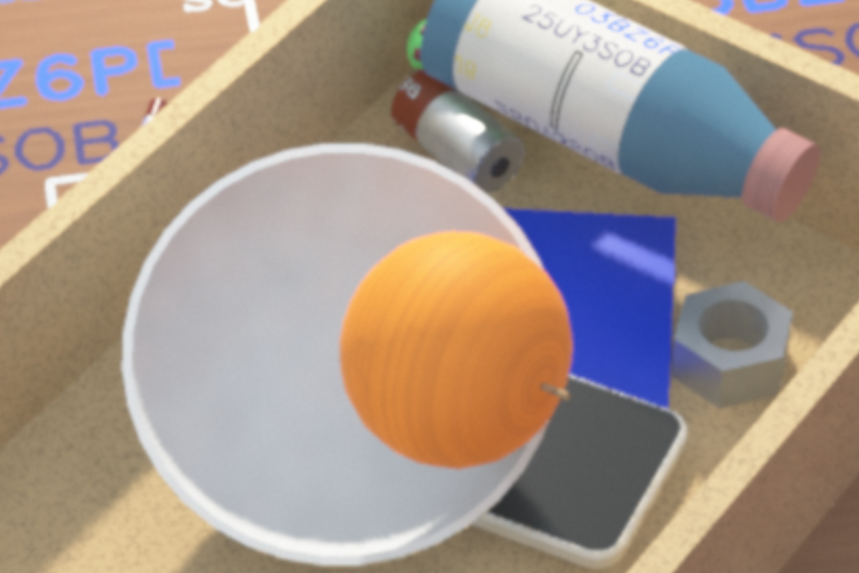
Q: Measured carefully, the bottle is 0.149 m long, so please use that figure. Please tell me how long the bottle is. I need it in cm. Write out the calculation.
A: Real size = 14.9 cm, as given
So the length is 14.9 cm.
